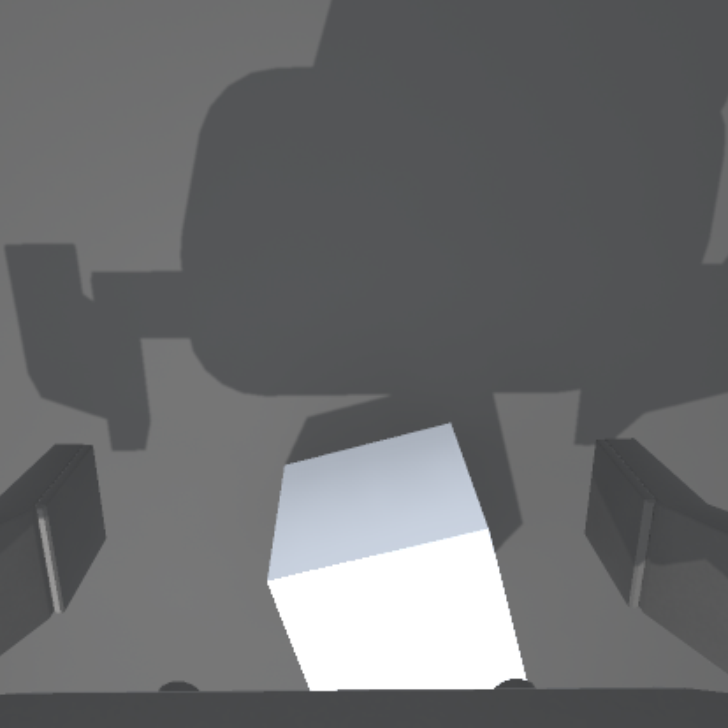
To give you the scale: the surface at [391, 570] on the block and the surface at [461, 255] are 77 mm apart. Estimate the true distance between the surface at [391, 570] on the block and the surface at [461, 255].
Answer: 77 mm
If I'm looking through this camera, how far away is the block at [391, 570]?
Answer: 140 mm
